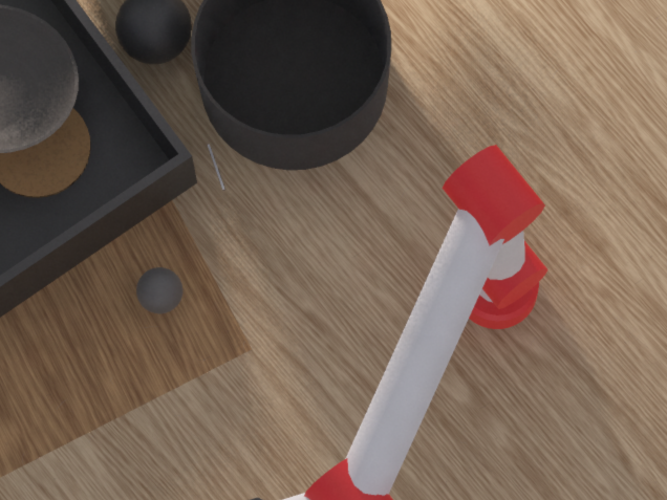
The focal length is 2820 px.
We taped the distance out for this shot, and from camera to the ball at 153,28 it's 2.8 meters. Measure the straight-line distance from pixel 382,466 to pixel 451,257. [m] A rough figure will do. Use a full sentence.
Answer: The vector from pixel 382,466 to pixel 451,257 has a length of 0.2 meters.
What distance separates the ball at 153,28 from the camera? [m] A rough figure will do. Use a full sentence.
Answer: Relative to the camera, the ball at 153,28 sits at a depth of 2.8 meters.
